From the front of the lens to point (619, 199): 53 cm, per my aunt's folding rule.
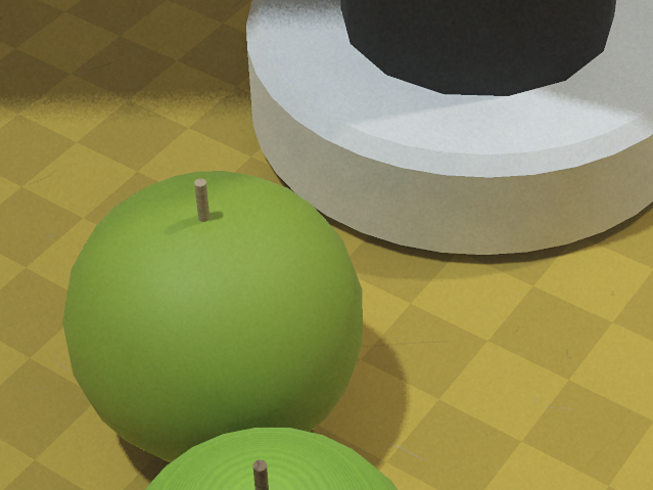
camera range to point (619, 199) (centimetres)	53
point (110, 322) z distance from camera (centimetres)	42.6
